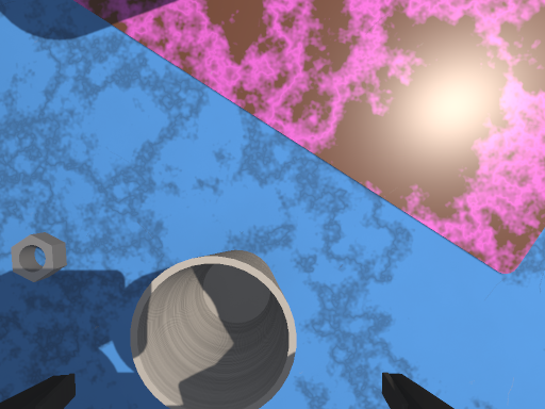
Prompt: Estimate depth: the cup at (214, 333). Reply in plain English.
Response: Seen from the camera, the cup at (214, 333) lies at a depth of 20.4cm.

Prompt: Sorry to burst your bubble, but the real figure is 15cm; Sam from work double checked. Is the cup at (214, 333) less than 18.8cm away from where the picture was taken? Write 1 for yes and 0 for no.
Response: 1

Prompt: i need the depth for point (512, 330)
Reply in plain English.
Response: Point (512, 330) is at a depth of 16.2cm.

